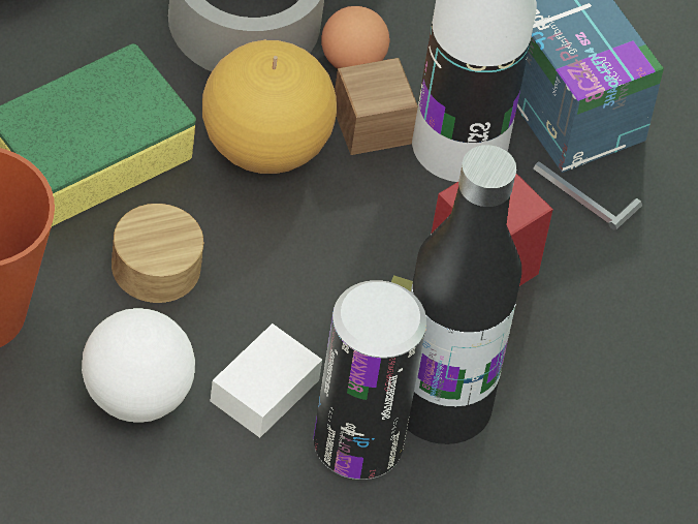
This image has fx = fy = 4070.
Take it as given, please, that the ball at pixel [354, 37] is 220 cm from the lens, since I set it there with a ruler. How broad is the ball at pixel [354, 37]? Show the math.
Distance ≈ 220.0 cm (from the question)
Endpoints: (321, 41), (387, 29)
Apparent size = √((387 - 321)² + (41 - 29)²) = 67 px
Physical size = distance · apparent size / focal length = 220.0 · 67 / 4070 = 3.6 cm
